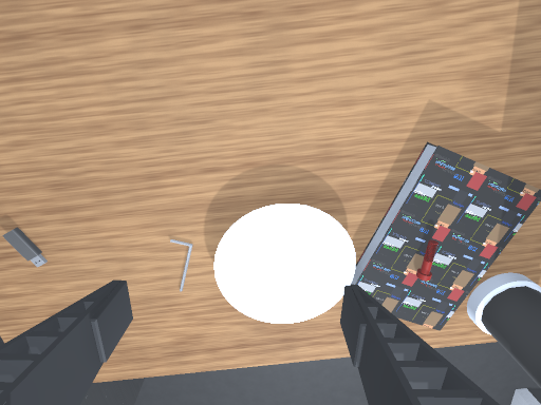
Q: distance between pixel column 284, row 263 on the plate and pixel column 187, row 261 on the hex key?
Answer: 11.8 cm
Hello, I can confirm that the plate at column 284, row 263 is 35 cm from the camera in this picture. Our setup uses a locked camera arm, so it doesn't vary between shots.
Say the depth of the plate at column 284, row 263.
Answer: 35 cm
